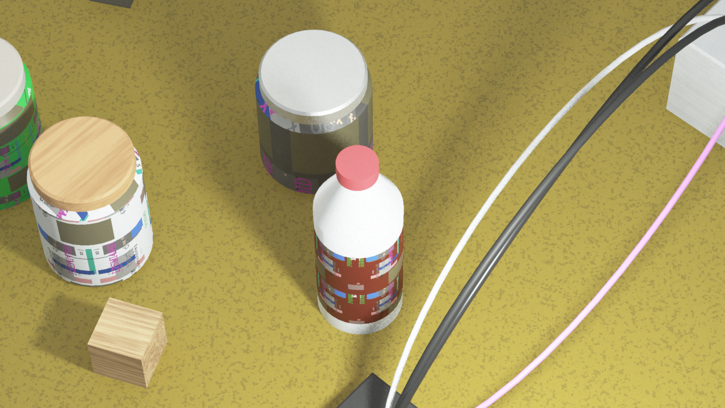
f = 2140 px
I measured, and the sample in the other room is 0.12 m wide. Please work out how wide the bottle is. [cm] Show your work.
Distance ≈ 153.4 cm
Endpoints: (314, 239), (403, 239)
Span in pixels = 403 − 314 = 89 px
True span = distance × span in pixels / focal length = 153.4 × 89 / 2140 = 6.4 cm
